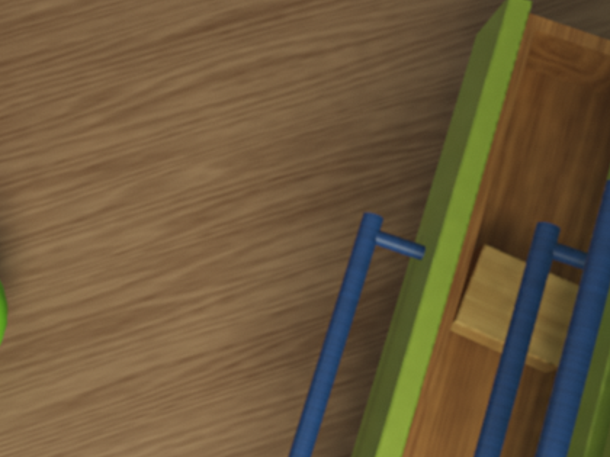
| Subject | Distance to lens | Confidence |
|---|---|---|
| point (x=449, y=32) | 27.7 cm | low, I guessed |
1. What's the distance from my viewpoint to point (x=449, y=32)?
83.3 cm
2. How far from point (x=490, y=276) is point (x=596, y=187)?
9.2 cm
